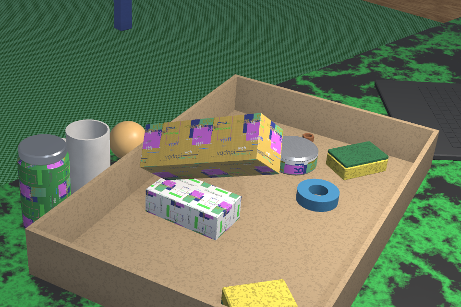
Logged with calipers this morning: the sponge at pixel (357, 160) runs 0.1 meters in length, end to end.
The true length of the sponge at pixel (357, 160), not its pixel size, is 0.1 meters.
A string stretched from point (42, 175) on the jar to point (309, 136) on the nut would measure 0.53 meters.
